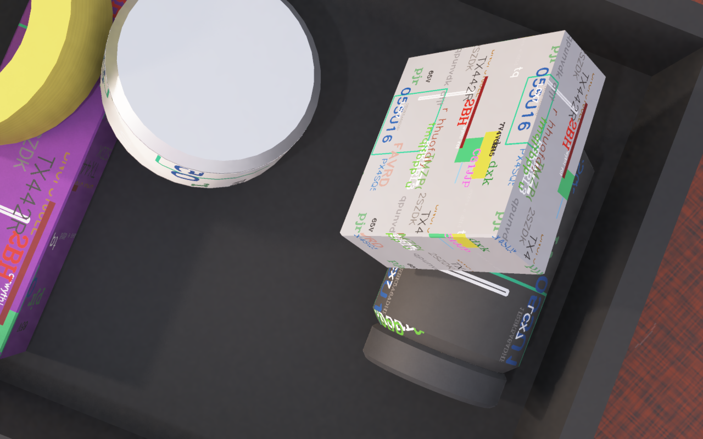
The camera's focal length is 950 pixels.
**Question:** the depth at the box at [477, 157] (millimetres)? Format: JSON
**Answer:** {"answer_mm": 322}

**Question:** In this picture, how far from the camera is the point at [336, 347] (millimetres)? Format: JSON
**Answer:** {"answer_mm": 430}

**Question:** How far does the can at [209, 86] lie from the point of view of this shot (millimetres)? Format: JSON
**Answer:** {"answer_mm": 367}

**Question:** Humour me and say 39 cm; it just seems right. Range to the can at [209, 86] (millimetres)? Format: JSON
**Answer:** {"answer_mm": 367}

